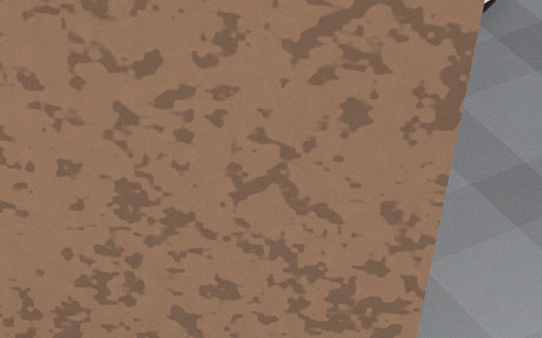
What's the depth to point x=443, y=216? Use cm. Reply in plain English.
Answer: I'd estimate 41.7 centimetres.
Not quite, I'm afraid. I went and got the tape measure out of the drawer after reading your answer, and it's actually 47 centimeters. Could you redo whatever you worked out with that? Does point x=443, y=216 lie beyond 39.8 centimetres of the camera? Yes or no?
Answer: Yes.
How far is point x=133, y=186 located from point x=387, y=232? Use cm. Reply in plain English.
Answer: It comes to 3.9 centimetres.
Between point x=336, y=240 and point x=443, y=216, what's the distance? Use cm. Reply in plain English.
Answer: It comes to 25.1 centimetres.
